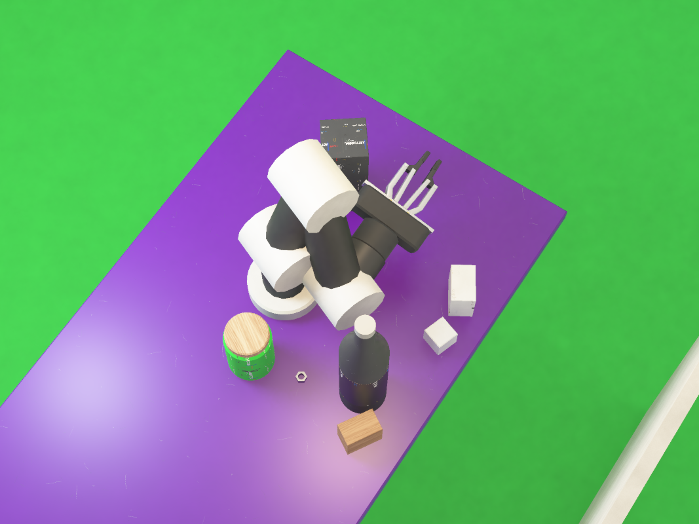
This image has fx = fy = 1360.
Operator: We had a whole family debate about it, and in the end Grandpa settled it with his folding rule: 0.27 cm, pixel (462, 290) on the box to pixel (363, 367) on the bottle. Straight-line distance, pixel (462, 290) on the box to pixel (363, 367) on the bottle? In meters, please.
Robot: Roughly 0.27 m. The 0.27 cm figure must have the wrong number or unit.
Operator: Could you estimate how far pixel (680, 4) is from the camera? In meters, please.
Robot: About 3.24 m.
